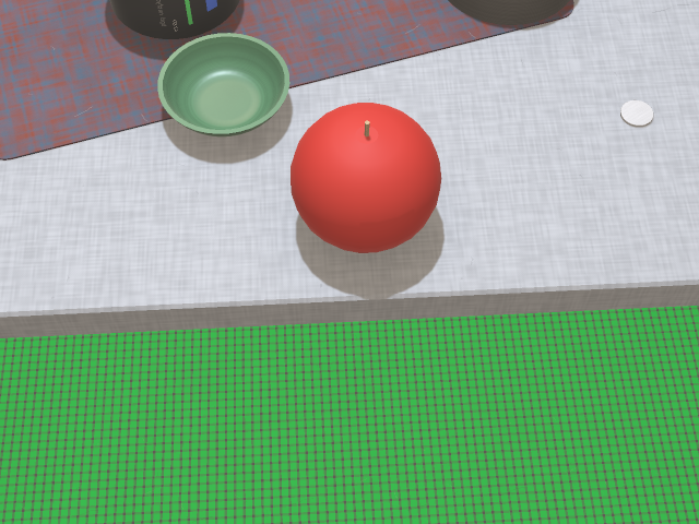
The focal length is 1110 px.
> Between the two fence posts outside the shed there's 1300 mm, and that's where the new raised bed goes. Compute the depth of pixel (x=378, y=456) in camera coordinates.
Depth: 1364 mm.
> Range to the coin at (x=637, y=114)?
Roughly 687 mm.
